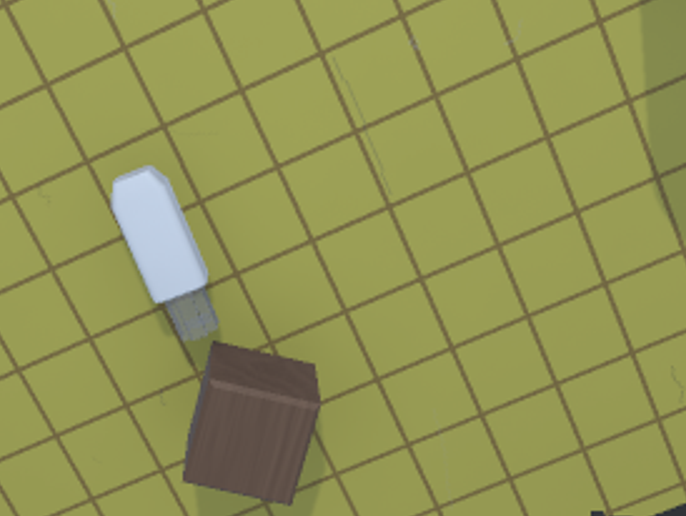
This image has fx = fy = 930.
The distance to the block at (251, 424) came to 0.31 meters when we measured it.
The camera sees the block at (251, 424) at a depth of 0.31 meters.
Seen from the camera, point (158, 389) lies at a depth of 0.34 meters.
